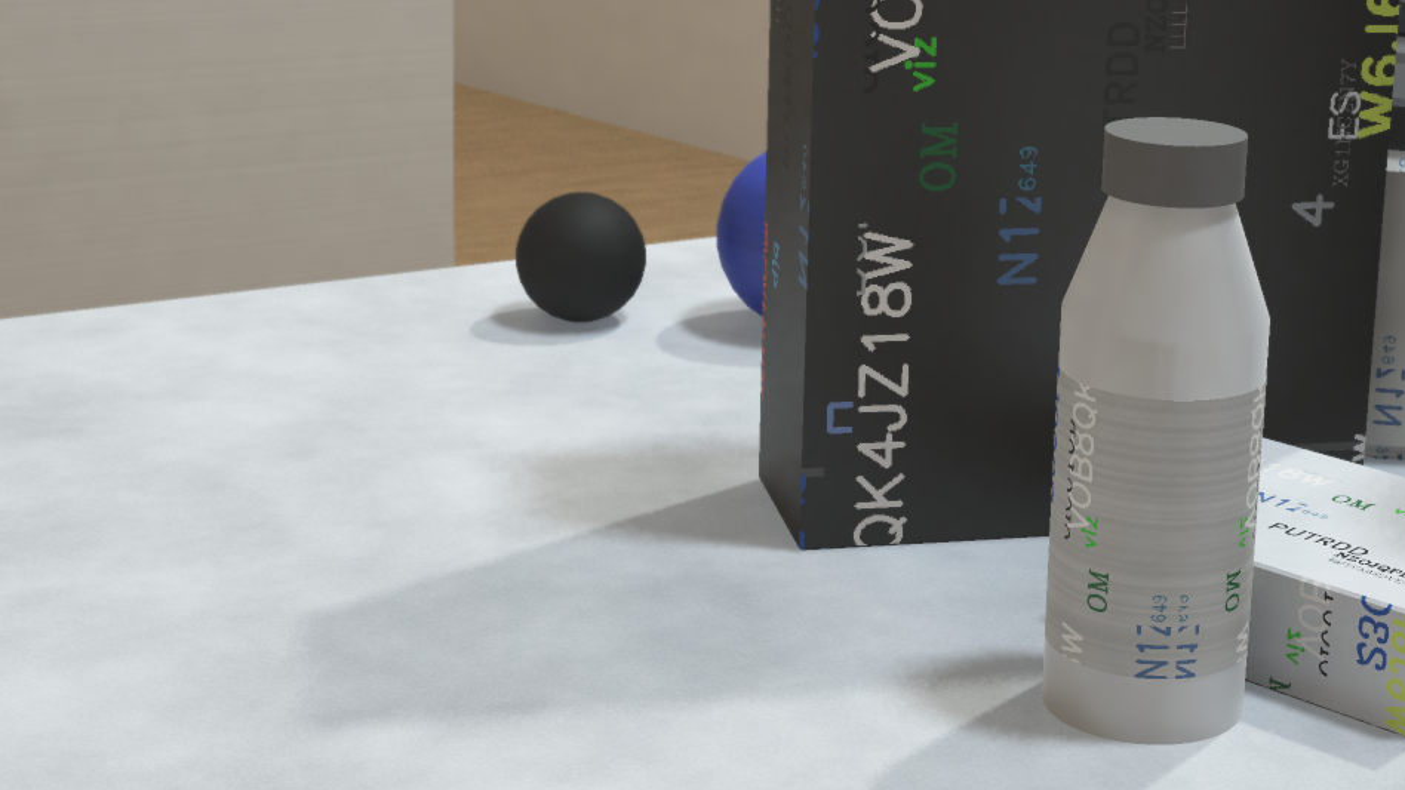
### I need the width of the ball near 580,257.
Roughly 1.6 in

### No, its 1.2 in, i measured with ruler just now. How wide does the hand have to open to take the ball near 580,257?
1.2 in

